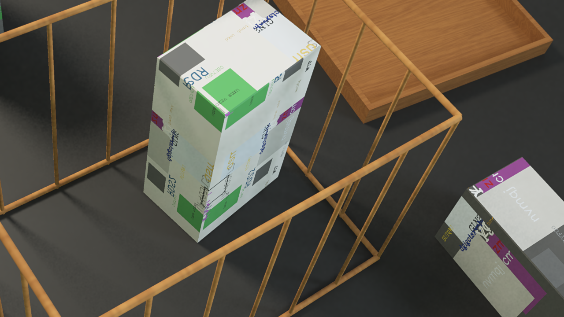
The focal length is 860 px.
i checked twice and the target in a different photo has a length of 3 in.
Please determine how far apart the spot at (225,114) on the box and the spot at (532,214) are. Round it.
10 in.

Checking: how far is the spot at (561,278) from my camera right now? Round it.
24 in.

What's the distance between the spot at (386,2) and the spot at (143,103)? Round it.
11 in.

